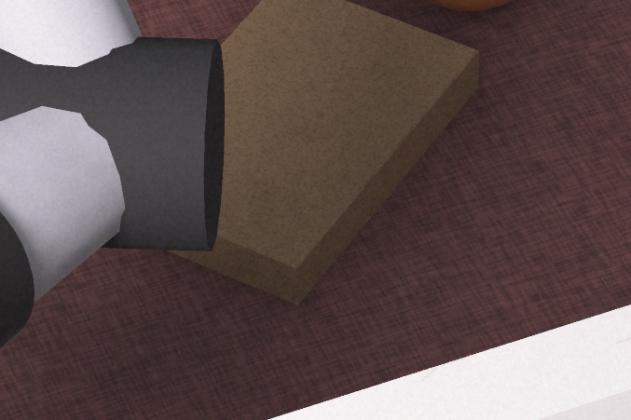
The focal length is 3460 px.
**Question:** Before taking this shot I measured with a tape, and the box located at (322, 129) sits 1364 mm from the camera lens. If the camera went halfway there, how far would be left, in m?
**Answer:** 0.682

